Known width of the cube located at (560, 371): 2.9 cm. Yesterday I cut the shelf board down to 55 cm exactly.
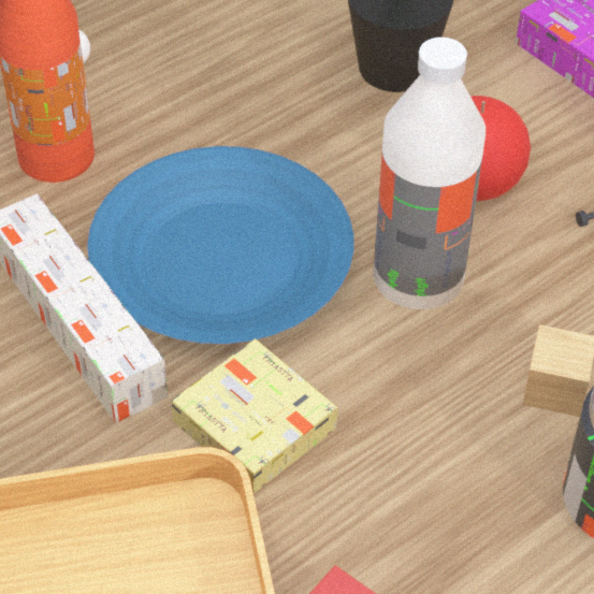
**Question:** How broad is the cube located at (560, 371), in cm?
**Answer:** 2.9

